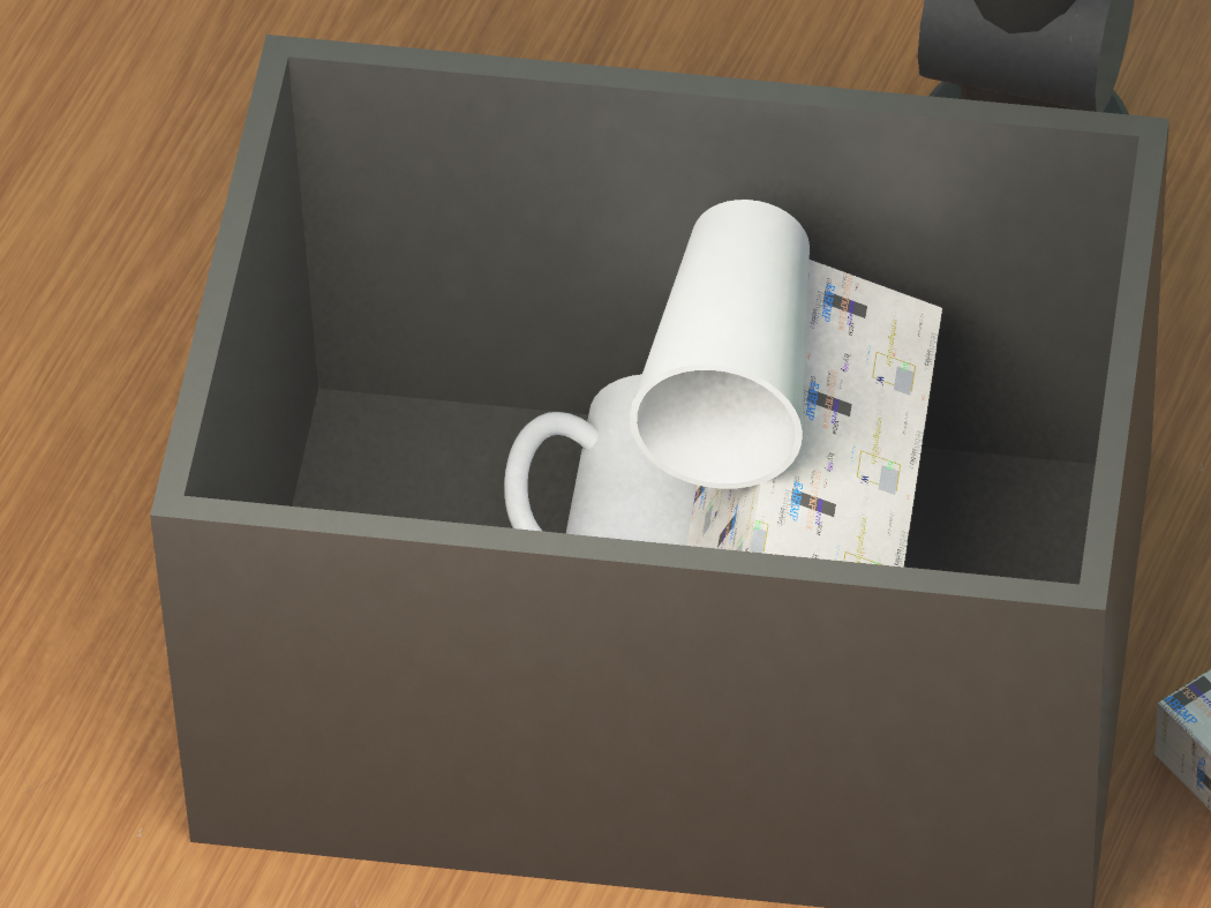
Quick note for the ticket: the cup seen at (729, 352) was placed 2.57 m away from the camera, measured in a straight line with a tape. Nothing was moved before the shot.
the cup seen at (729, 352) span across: 0.06 m.
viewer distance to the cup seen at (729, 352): 2.57 m.
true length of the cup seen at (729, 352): 0.11 m.
